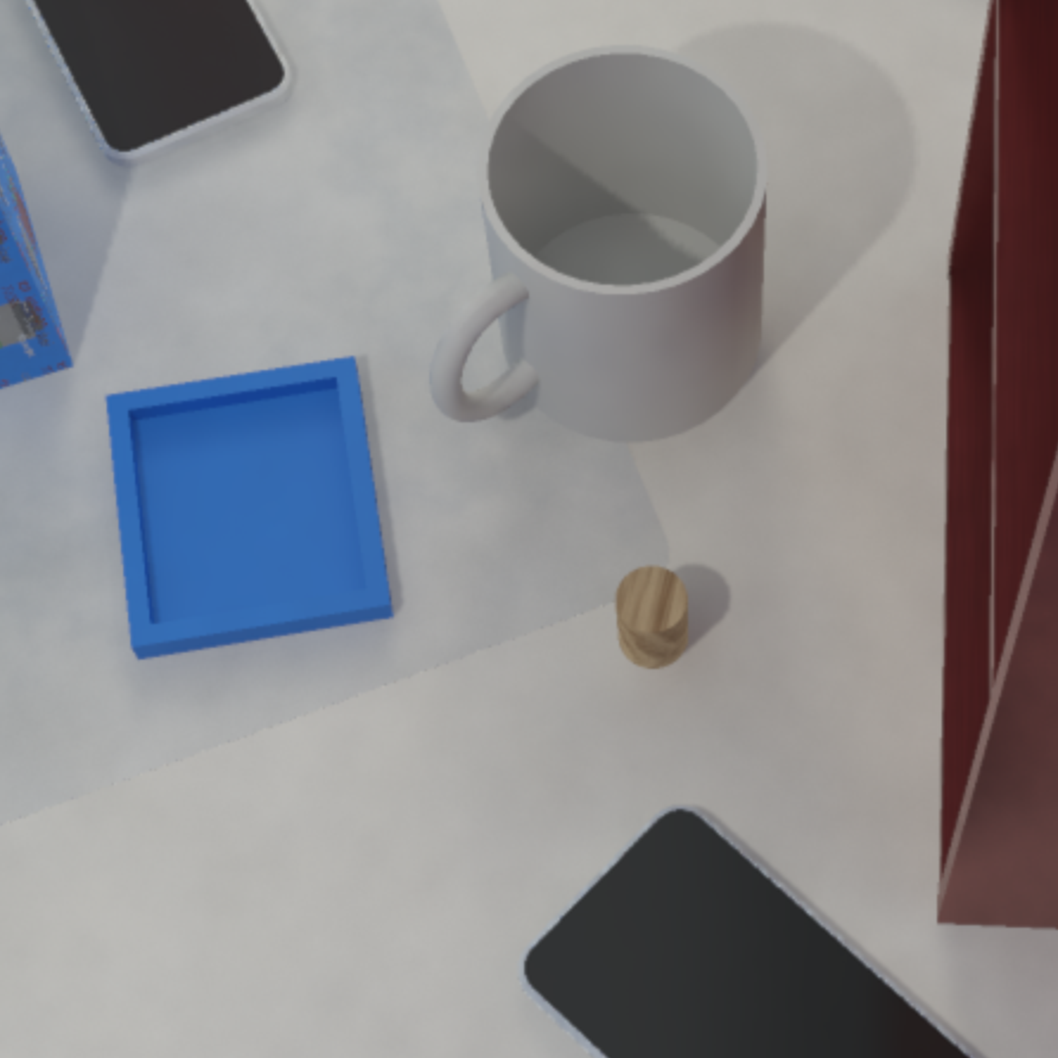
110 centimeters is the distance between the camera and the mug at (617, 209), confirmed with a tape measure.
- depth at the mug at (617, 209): 110 centimeters.
